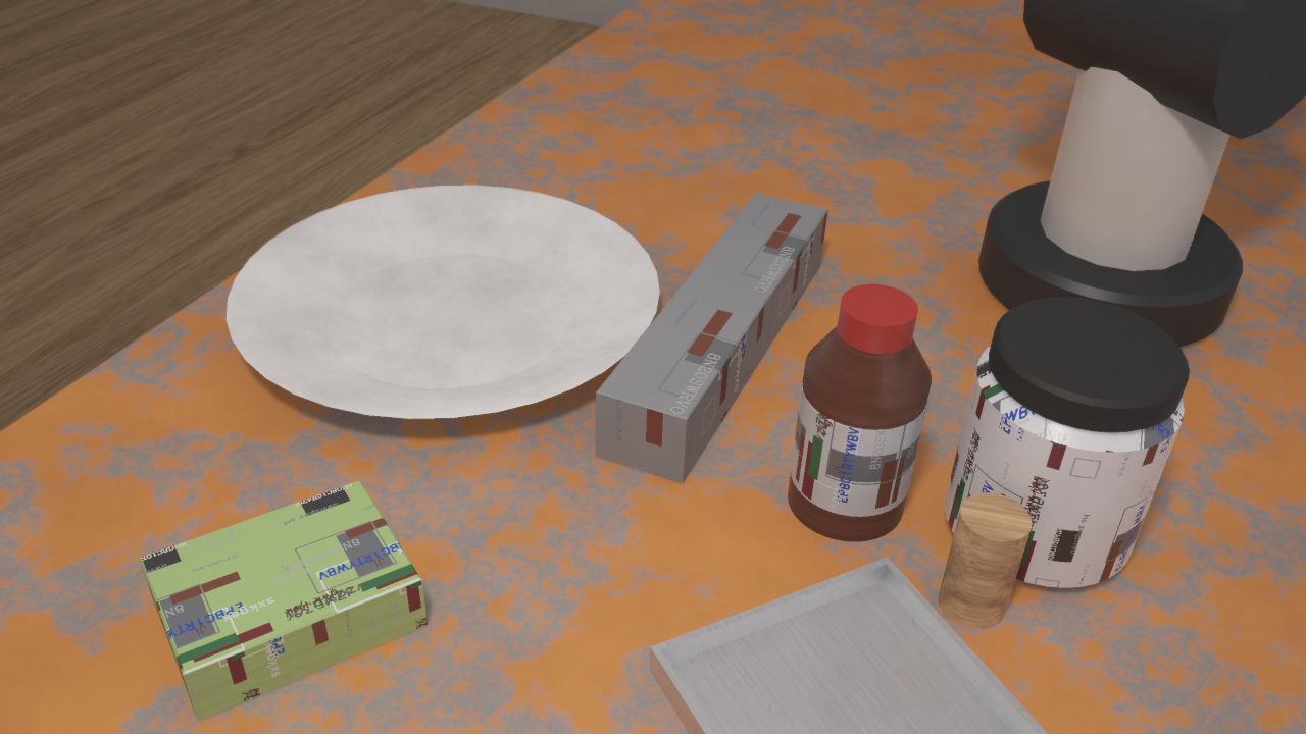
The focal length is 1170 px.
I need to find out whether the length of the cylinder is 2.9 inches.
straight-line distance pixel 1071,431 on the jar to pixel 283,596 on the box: 11.7 inches
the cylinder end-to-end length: 2.1 inches
